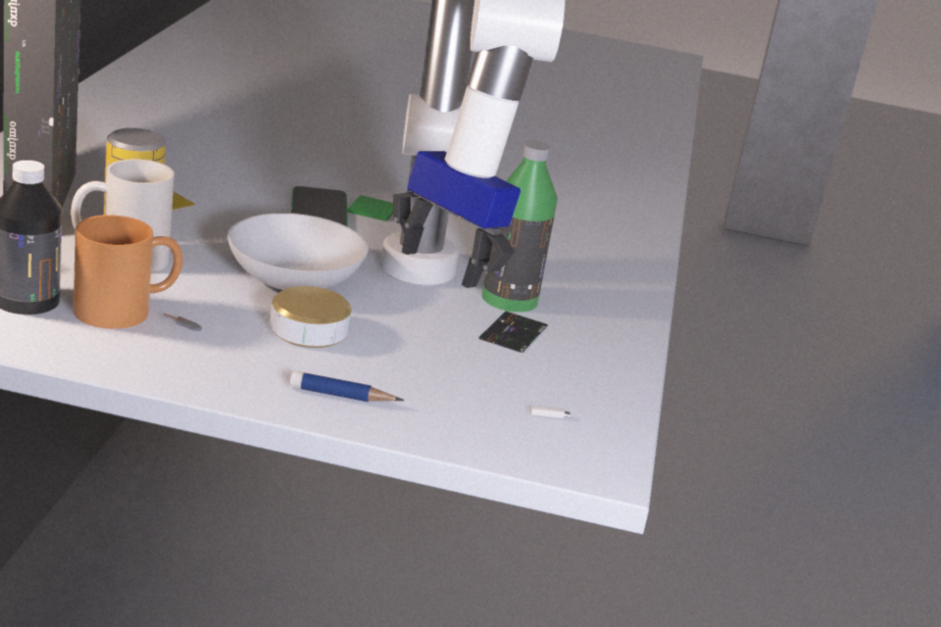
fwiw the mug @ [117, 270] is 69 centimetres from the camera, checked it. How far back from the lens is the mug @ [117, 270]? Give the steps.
Depth = 69.0 cm (your figure)
No estimate is needed, so the answer is 69.0 cm.
